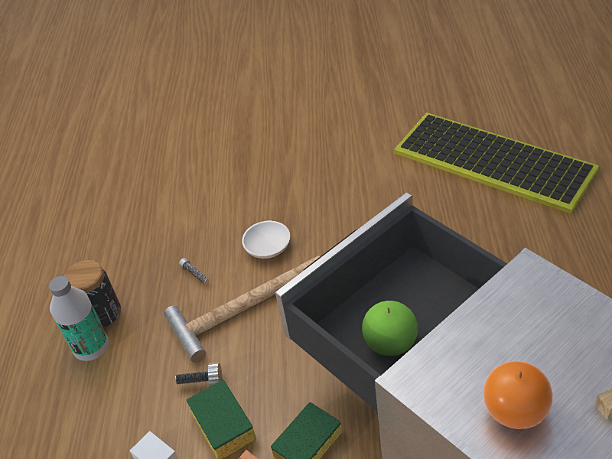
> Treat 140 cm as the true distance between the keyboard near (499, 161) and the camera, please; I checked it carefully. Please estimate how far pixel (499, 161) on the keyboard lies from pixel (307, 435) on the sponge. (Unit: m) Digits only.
0.624
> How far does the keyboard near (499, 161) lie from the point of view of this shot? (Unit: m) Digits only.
1.4
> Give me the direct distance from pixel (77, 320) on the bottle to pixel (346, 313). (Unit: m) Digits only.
0.394
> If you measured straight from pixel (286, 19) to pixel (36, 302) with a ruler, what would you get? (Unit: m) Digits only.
0.905
